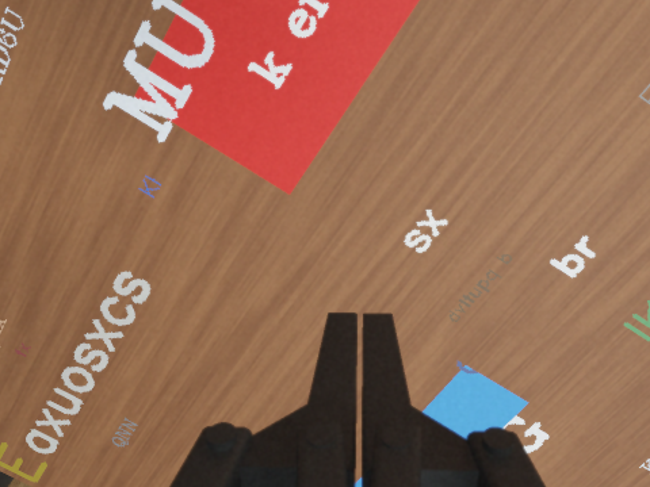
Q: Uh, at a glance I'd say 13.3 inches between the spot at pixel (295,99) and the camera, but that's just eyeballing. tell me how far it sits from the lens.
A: 7.9 inches
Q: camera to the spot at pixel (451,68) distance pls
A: 7.5 inches
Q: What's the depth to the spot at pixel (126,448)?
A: 11 inches
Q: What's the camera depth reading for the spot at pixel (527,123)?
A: 7.7 inches
